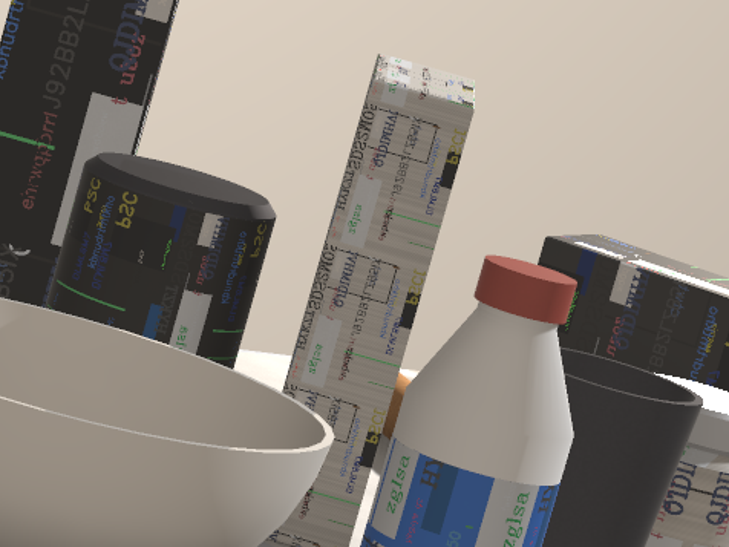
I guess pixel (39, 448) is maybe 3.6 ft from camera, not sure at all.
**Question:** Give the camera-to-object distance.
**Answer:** 5 ft.

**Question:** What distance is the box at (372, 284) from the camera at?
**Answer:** 5.8 ft.

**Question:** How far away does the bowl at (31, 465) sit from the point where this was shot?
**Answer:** 5 ft.

